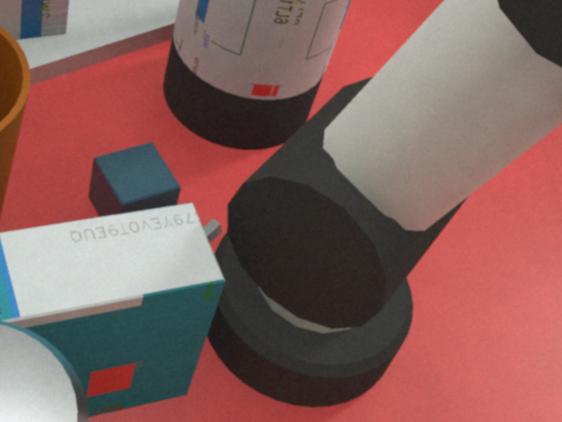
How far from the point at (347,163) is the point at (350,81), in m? 0.247 m
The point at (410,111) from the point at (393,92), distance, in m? 0.011 m
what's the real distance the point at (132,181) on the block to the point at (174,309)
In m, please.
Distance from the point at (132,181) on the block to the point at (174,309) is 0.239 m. 0.239 m
